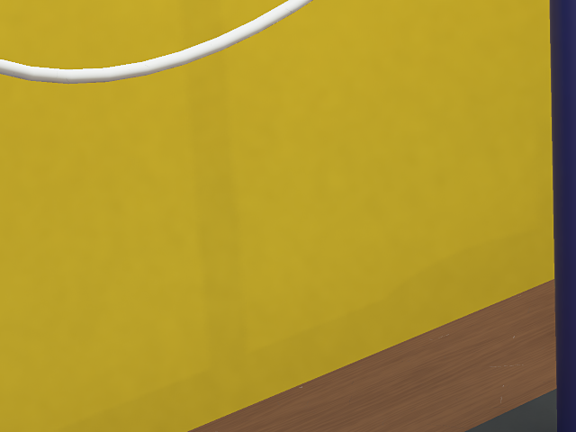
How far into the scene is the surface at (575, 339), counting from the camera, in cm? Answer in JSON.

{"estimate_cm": 107.3}

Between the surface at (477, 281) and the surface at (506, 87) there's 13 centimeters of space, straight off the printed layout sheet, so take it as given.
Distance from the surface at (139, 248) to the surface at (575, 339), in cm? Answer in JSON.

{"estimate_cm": 35}

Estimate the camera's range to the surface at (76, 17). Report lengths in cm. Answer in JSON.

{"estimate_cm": 125.5}

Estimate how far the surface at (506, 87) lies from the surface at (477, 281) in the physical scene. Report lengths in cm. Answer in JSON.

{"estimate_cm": 13}

